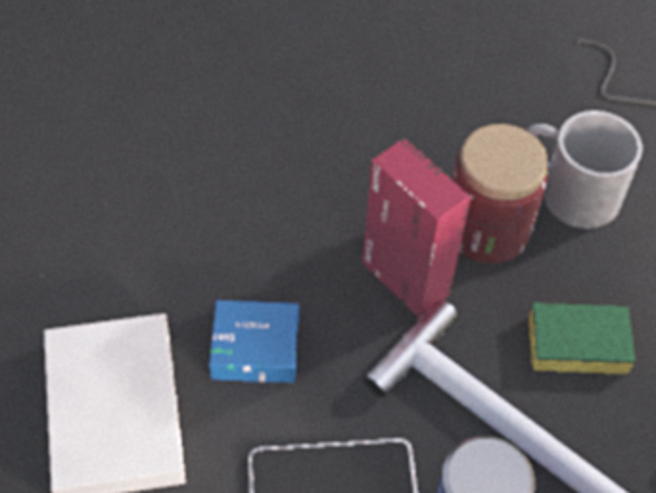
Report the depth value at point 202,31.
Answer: 1.383 m
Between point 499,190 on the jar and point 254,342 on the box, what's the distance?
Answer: 0.269 m
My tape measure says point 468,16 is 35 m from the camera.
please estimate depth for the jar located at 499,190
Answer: 1.12 m
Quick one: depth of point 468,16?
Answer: It looks closer to 1.408 m, so I'd double-check that 35 m.
